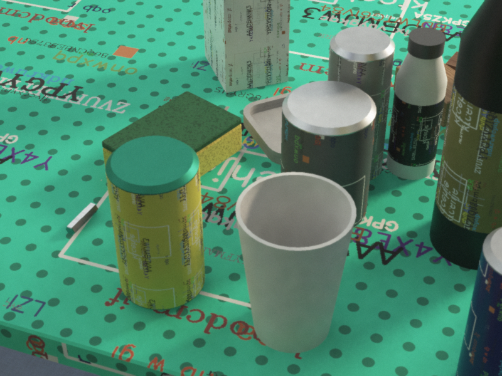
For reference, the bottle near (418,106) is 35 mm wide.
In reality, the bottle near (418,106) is 35 mm wide.
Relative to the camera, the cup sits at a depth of 507 mm.
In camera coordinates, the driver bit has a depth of 648 mm.
